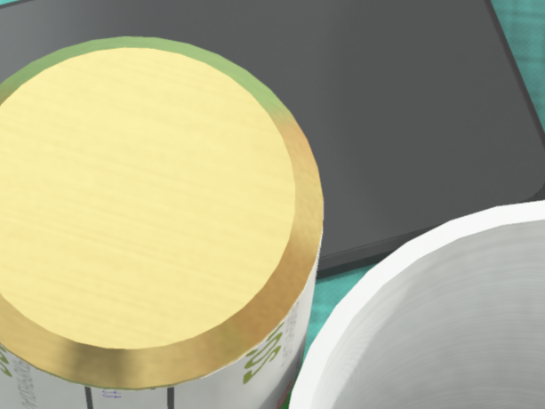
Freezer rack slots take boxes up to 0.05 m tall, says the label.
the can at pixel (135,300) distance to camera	0.27 m.
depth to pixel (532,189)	0.42 m.
